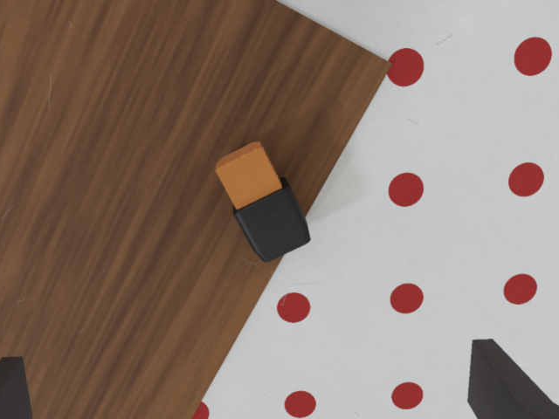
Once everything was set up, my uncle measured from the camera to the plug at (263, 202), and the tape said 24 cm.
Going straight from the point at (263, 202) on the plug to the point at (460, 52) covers 10 cm.
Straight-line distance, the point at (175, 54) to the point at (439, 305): 16 cm.
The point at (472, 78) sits 25 cm from the camera.
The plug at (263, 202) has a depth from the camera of 24 cm.
